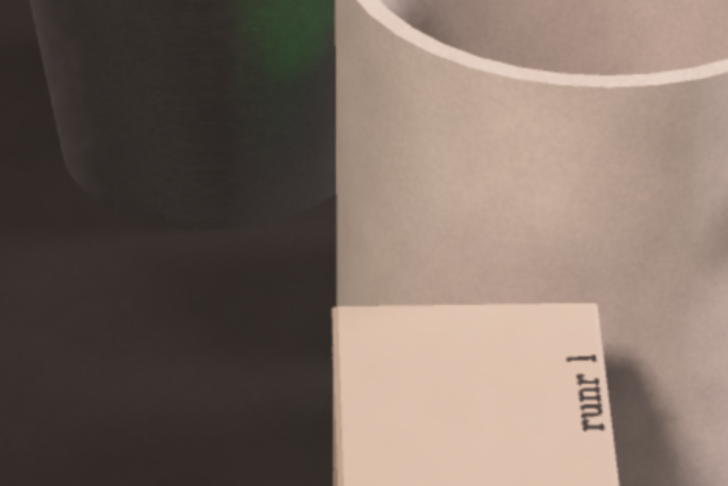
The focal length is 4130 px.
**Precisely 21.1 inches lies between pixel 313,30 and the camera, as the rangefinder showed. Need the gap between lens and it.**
21.1 inches.

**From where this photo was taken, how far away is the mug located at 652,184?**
~17.2 inches.

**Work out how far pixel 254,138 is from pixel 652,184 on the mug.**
~4.6 inches.

